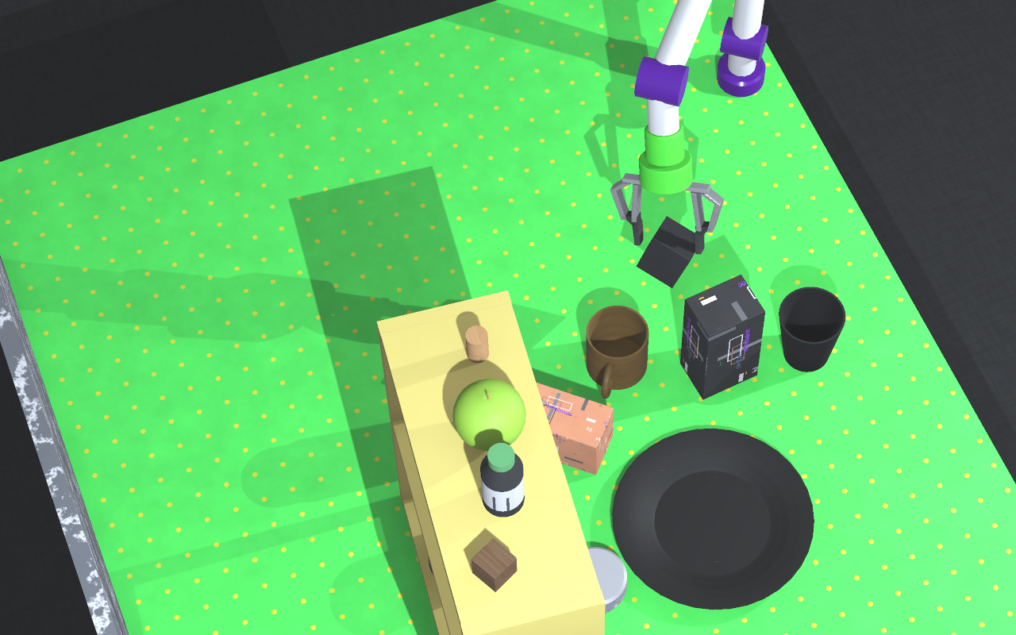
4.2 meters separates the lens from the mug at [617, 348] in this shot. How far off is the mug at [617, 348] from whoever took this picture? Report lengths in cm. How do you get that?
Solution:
Distance = 420.0 cm (as stated)
There's nothing to calculate: the depth is 420.0 cm.
